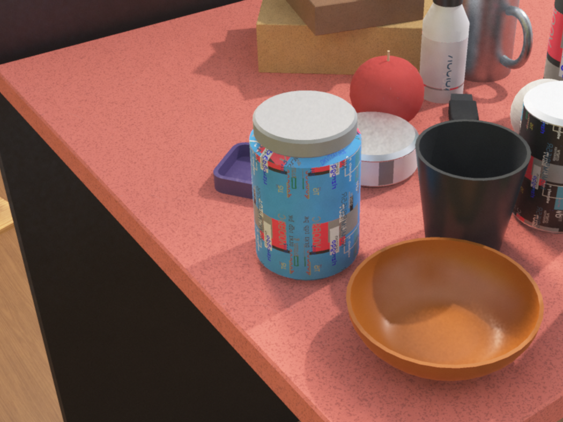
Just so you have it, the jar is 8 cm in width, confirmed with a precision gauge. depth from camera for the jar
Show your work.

Physical size ≈ 8.0 cm, as given
Endpoints: (252, 185), (360, 185)
Apparent size = 360 − 252 = 108 px
Focal length ≈ 920 px
Distance = focal length × physical size / apparent size = 920 × 8.0 / 108 = 68.1 cm
